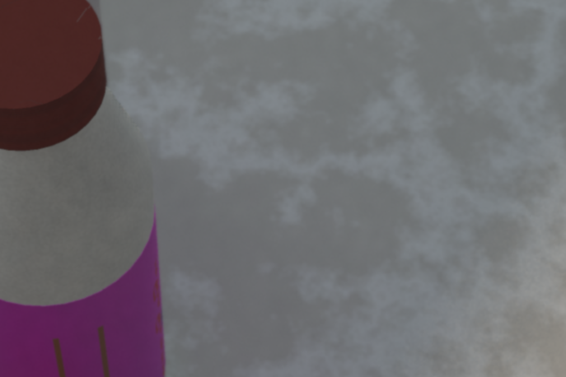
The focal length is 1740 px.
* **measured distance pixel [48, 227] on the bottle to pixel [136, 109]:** 15 centimeters.
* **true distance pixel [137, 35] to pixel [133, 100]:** 2.2 centimeters.
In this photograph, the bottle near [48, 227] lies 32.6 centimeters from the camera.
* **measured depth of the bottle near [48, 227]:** 32.6 centimeters.
